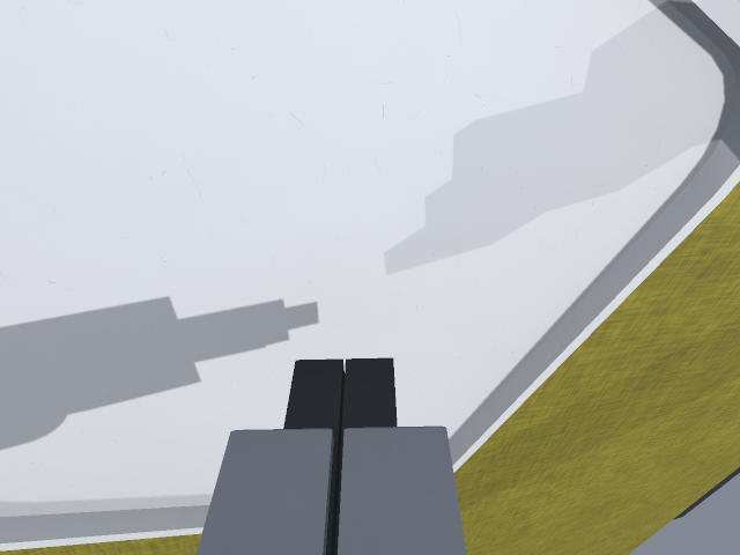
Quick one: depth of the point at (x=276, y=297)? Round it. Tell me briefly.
Looks like 0.14 metres.
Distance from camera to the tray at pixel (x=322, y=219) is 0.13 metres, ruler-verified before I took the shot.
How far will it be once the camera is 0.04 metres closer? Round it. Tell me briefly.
It works out to 0.09 metres.
